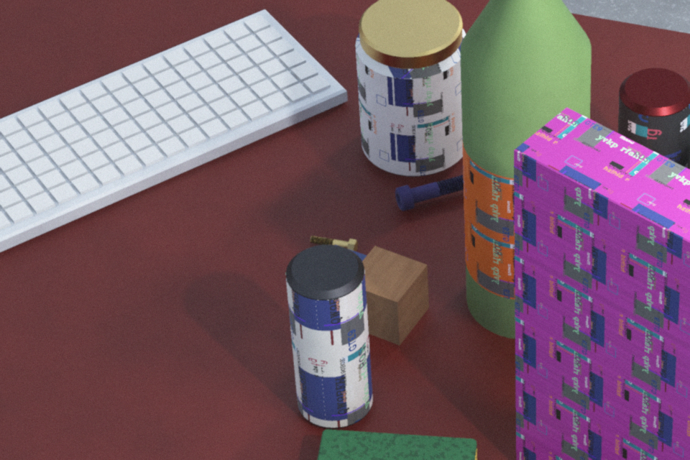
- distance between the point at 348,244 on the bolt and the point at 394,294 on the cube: 0.3 ft.
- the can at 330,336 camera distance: 5.6 ft.
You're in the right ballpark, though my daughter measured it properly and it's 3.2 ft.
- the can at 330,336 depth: 3.2 ft.
